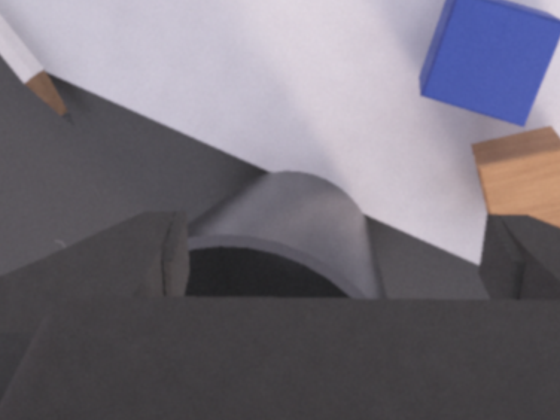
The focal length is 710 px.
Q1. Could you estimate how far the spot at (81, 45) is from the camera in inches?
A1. 9.8

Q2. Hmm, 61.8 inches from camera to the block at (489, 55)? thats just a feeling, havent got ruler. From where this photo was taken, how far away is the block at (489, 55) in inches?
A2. 7.7

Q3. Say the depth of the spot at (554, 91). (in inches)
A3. 8.9

